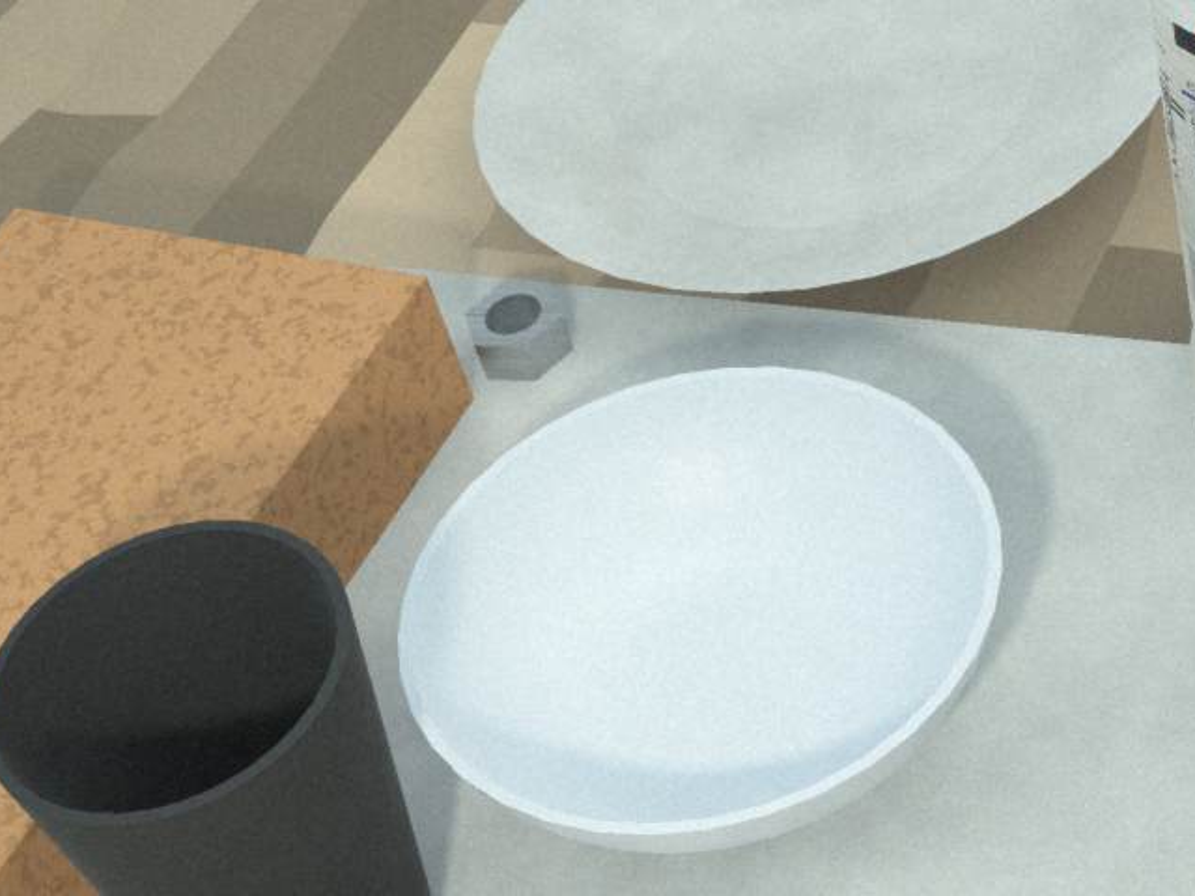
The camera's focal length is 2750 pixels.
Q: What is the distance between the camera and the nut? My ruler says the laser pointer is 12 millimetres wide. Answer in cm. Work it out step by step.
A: True span ≈ 2.5 cm
Endpoints: (474, 346), (561, 317)
Span in the image = √((561 - 474)² + (346 - 317)²) = 92 px
Depth = focal length × true span / span in the image = 2750 × 2.5 / 92 = 74.7 cm
